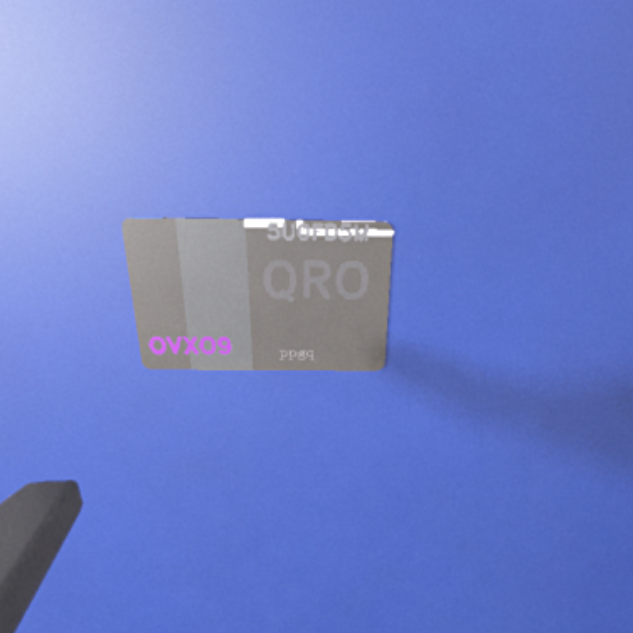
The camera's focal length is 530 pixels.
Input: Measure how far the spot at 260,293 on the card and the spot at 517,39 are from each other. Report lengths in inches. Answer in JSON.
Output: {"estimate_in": 4}
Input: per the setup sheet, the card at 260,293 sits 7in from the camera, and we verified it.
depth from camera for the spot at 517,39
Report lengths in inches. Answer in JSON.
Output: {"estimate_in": 6}
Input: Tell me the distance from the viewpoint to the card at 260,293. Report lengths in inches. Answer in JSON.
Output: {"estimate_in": 7}
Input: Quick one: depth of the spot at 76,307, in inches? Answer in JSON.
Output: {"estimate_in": 7}
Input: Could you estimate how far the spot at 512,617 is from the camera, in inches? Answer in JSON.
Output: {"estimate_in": 9}
